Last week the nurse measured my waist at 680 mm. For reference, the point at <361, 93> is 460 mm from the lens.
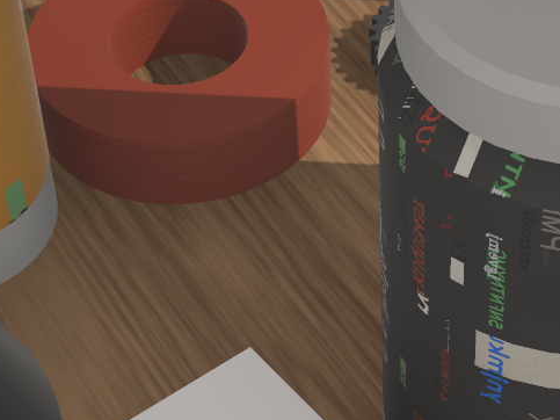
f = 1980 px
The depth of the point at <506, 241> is 295 mm.
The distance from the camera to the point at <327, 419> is 394 mm.
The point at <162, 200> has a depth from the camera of 437 mm.
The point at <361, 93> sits 460 mm from the camera.
